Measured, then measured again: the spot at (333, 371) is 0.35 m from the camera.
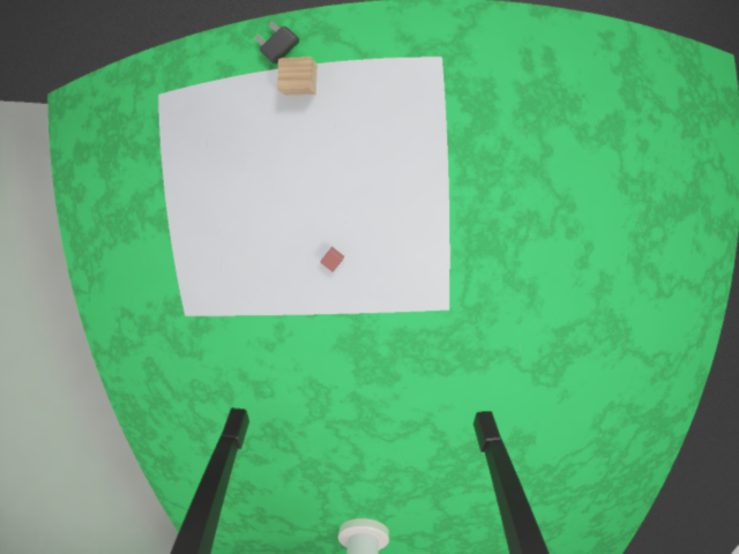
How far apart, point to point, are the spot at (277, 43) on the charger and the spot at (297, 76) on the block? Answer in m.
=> 0.042 m.
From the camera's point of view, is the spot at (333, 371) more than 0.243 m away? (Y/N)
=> Y.
